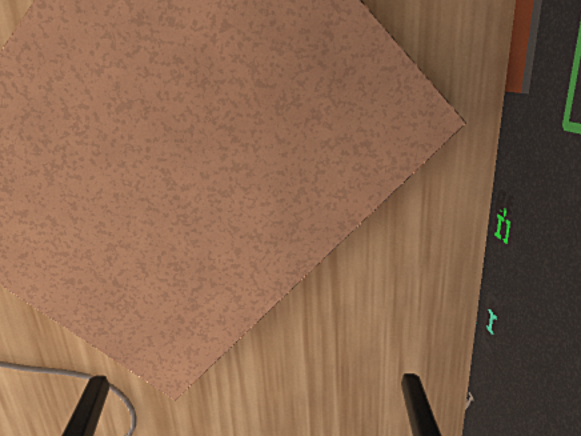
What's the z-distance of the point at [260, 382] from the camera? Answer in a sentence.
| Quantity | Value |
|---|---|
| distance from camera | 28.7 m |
That 28.7 m doesn't fit this picture. I'd estimate 28.7 cm.
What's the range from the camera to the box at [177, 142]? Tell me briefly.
Roughly 21.6 cm.
